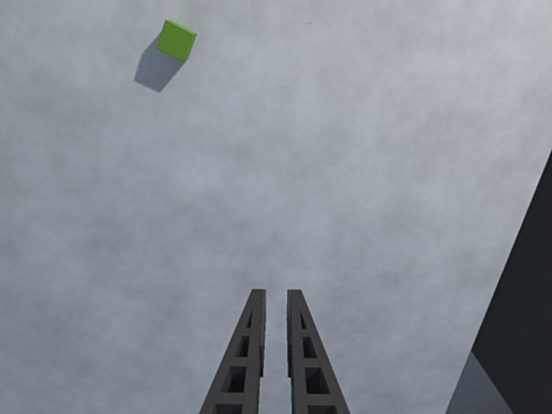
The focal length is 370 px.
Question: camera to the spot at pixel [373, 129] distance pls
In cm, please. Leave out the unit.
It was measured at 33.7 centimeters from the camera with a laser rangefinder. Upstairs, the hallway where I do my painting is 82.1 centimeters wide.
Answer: 33.7

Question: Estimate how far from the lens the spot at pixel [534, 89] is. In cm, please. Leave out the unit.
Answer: 32.9

